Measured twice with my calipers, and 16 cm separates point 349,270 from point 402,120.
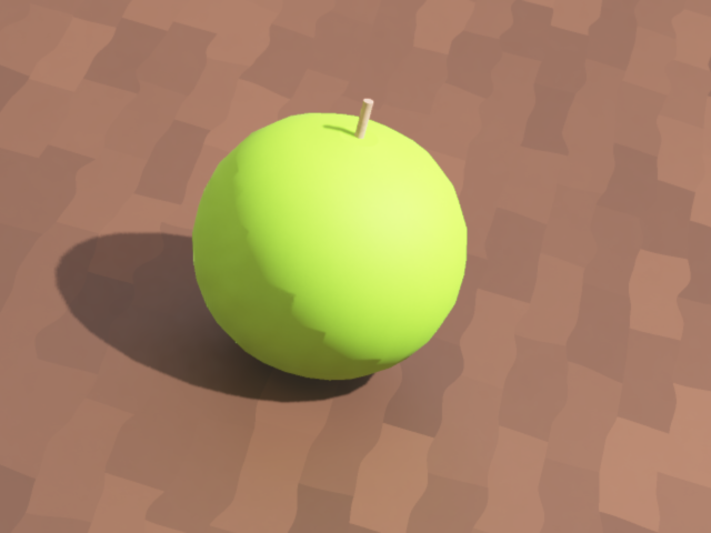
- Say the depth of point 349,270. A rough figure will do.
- Roughly 53 cm.
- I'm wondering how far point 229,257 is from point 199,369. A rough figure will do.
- Roughly 3 cm.
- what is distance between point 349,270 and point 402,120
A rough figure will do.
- 16 cm.
